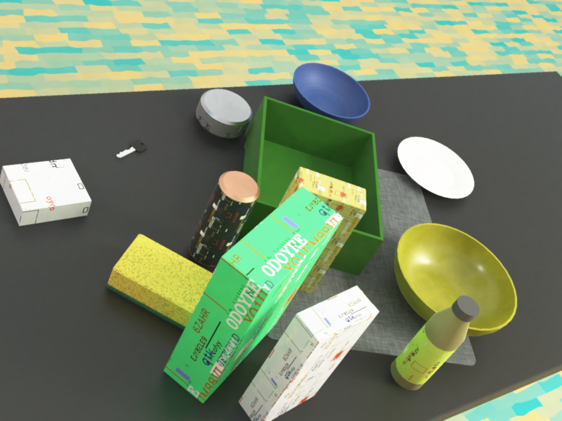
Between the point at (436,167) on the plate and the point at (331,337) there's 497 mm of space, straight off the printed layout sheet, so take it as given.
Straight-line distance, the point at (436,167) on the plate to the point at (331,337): 497 mm.
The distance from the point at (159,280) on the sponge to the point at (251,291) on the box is 157 mm.
